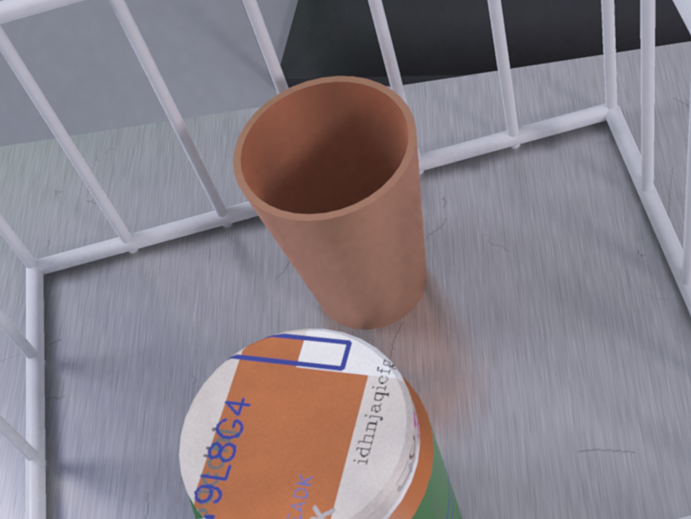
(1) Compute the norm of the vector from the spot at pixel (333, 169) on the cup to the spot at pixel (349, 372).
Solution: about 5.7 inches
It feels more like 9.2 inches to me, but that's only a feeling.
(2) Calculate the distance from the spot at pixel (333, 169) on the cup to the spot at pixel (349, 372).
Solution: about 5.7 inches
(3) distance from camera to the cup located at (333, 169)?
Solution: about 19 inches
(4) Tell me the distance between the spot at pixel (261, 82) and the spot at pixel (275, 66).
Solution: about 42 inches
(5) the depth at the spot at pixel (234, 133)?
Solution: about 22.7 inches
